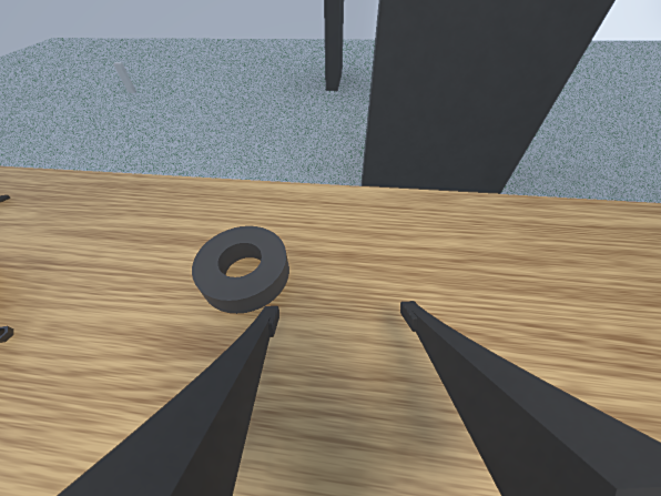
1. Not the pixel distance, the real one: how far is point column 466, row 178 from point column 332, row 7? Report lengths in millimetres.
I'd say 1851 millimetres.
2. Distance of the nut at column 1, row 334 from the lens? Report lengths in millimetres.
I'd say 183 millimetres.
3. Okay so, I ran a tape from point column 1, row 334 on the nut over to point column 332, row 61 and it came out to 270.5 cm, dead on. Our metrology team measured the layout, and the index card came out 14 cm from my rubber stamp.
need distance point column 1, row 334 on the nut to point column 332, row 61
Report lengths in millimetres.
That's given as 2705 millimetres.
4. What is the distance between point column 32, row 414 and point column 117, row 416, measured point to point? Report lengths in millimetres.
It comes to 48 millimetres.
